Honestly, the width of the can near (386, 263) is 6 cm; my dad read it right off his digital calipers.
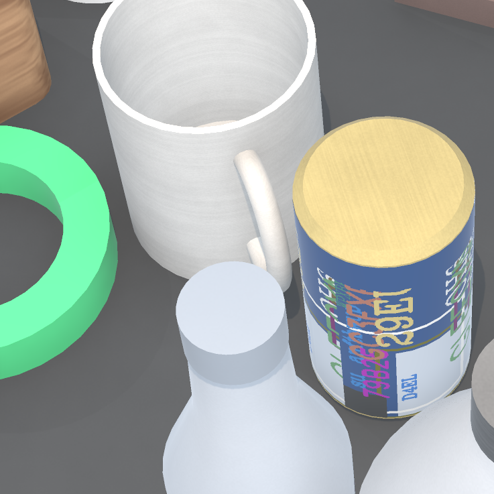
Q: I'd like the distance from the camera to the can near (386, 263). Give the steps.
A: Actual size = 6.0 cm (as stated)
Edges: (300, 267), (472, 267)
Size in the image = 472 - 300 = 172 px
Focal length ≈ 1850 px
Distance from the camera = focal length × actual size / size in the image = 1850 × 6.0 / 172 = 64.5 cm
